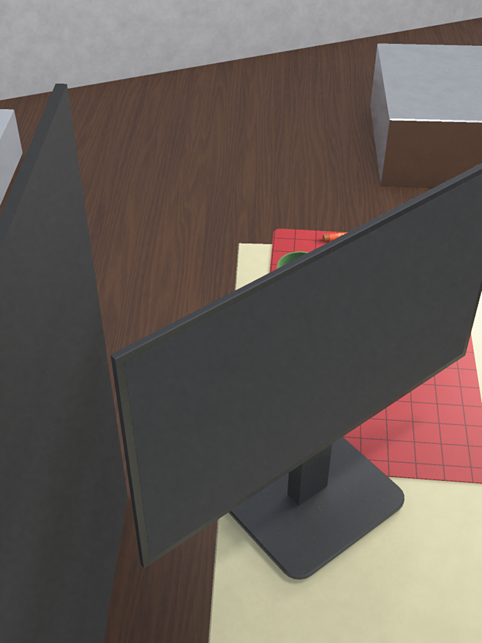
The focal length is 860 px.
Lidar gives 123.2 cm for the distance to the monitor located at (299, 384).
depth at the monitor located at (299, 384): 123.2 cm
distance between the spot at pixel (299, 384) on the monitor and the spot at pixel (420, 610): 43.7 cm
